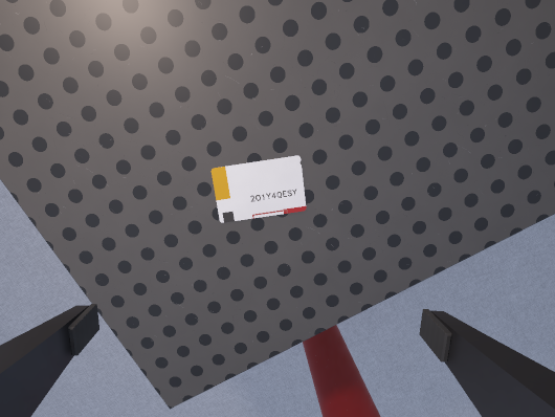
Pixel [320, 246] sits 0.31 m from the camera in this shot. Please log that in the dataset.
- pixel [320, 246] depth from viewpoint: 0.31 m
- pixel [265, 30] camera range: 0.276 m
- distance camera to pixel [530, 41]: 0.294 m
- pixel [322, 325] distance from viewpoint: 0.324 m
